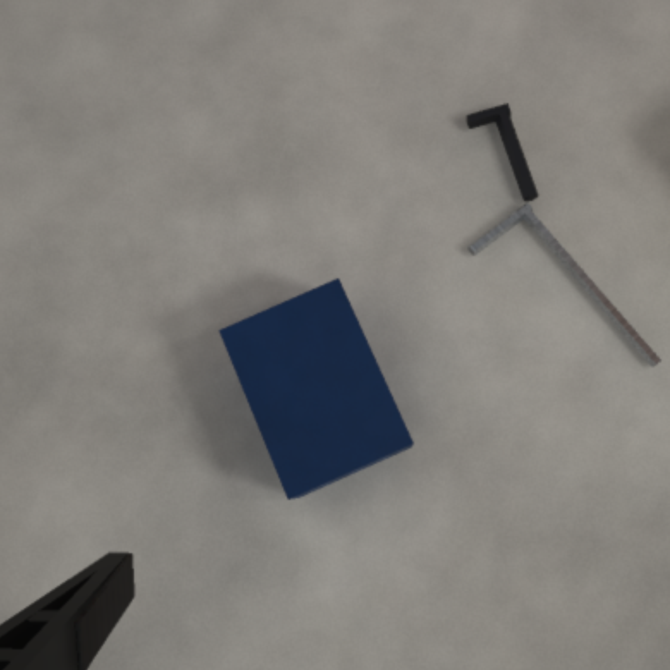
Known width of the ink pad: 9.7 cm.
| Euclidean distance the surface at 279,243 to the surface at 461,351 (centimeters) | 7.9 |
